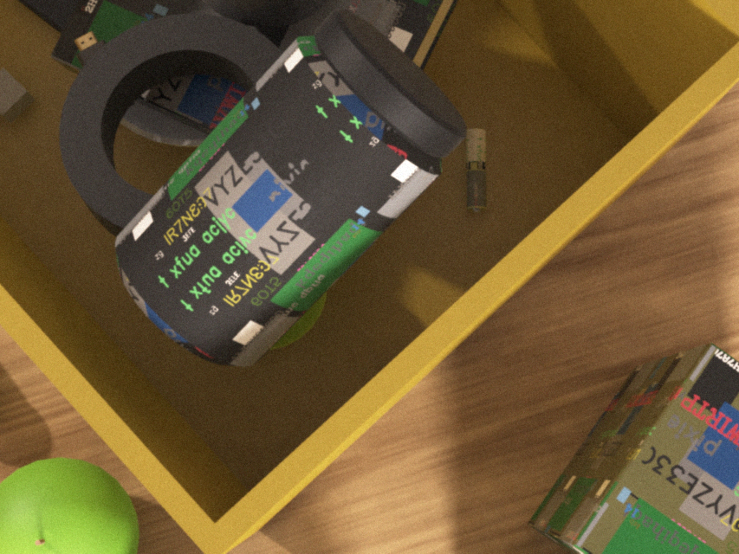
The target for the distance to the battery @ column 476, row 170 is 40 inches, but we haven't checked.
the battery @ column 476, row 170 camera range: 30.3 inches
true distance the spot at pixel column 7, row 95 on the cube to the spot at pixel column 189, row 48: 5.6 inches
